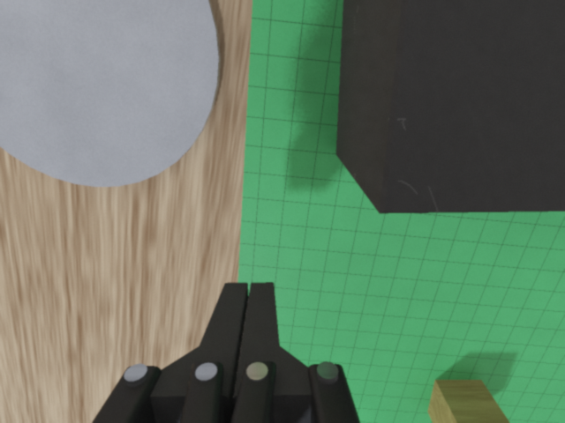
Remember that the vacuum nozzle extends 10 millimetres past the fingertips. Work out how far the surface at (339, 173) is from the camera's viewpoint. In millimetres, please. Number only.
133
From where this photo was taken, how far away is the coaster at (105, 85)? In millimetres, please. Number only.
117
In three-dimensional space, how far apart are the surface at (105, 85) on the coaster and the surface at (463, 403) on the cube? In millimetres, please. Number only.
219
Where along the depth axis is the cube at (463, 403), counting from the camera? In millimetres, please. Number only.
163
